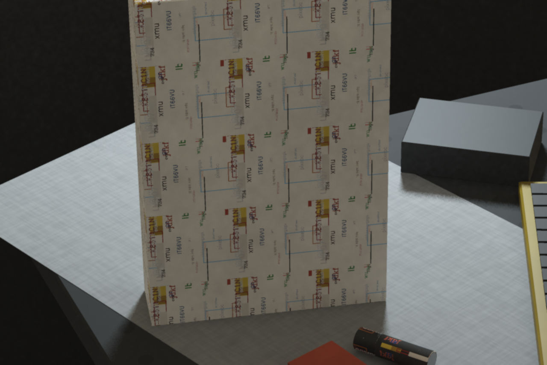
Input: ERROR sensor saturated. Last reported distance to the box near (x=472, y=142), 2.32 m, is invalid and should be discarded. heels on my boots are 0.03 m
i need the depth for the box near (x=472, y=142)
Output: Depth: 1.87 m.
